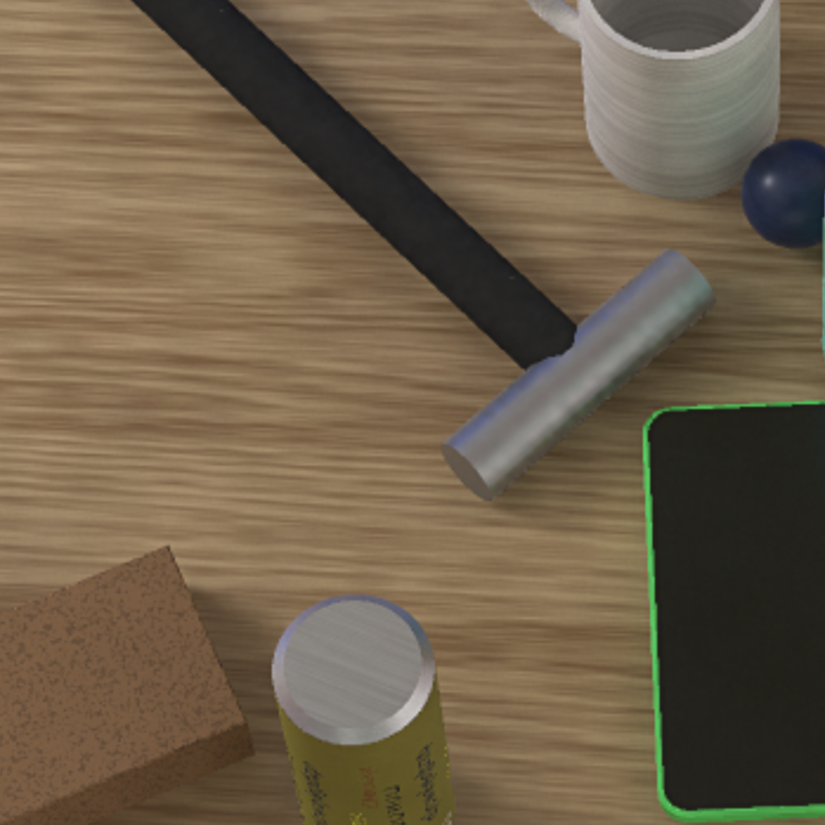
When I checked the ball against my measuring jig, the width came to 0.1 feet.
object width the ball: 0.1 feet
